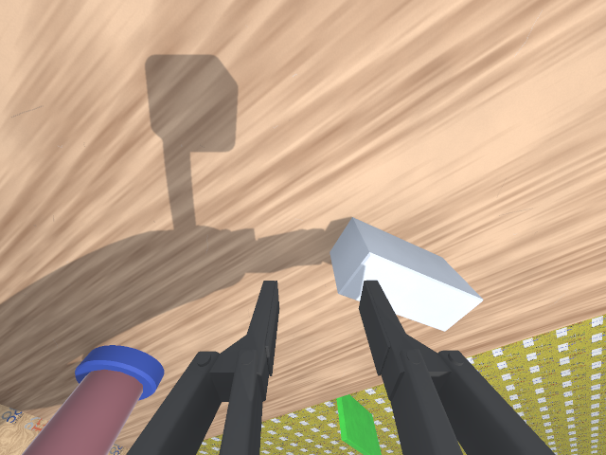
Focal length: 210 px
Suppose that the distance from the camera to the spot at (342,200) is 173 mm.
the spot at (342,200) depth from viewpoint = 173 mm
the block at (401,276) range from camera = 142 mm
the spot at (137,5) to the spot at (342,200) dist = 171 mm
